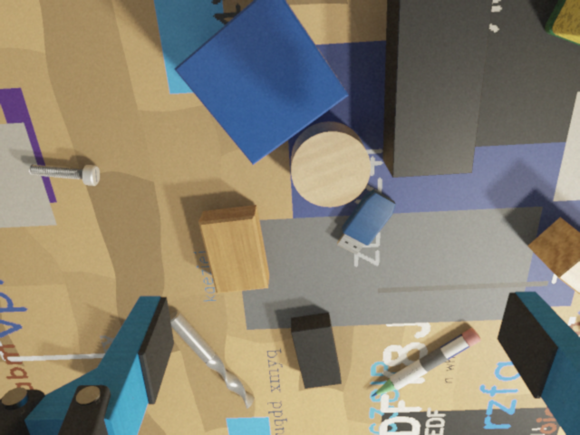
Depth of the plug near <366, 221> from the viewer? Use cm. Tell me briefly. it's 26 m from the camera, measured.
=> I think there's been a mix-up: it looks like 25.6 centimetres, not 26 m.
